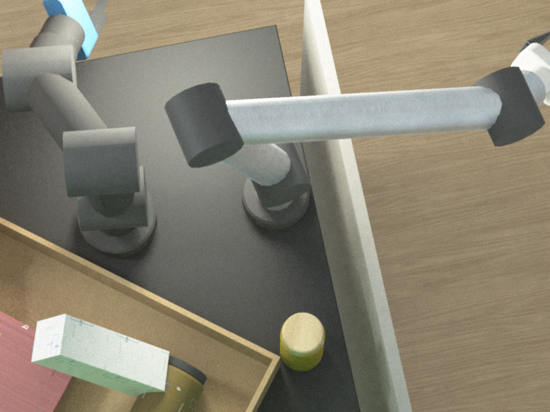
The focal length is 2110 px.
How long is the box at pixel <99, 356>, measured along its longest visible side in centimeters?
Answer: around 22 centimetres
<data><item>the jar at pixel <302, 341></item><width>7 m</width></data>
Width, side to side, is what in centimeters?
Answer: I think there's been a mix-up: it looks like 7 centimetres, not 7 m.
